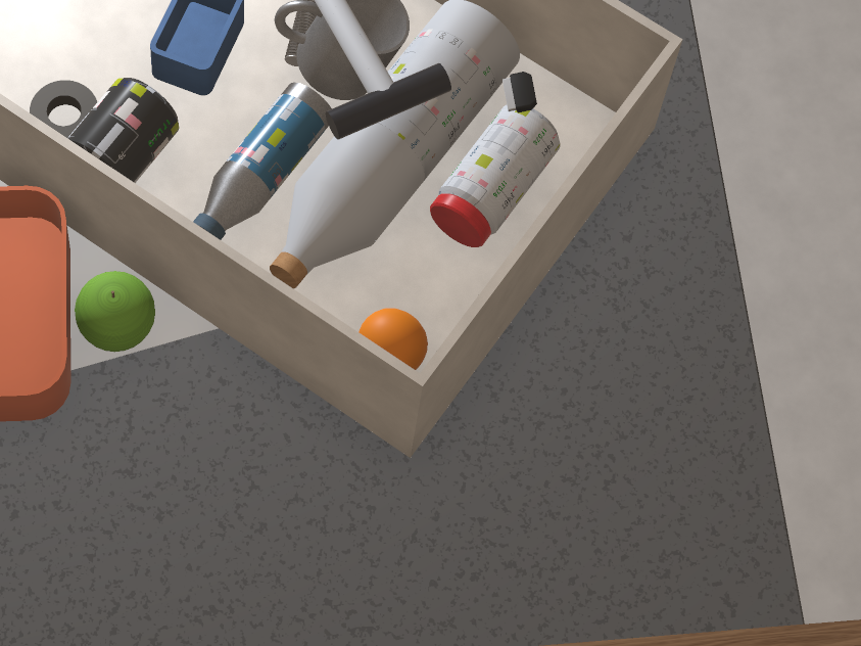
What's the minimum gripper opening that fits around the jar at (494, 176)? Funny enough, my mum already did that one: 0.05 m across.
0.05 m
